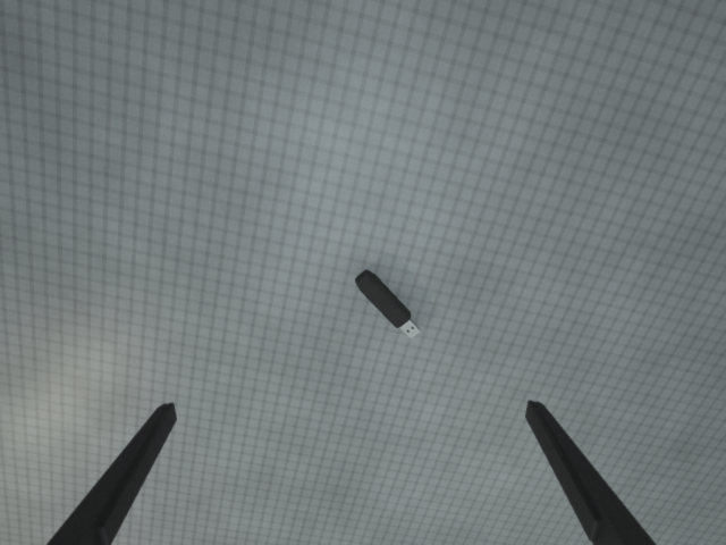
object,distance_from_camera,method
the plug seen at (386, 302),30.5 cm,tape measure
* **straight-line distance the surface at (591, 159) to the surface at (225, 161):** 22.8 cm
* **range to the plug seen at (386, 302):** 30.5 cm
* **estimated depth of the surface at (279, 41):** 25.2 cm
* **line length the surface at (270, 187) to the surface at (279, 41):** 8.4 cm
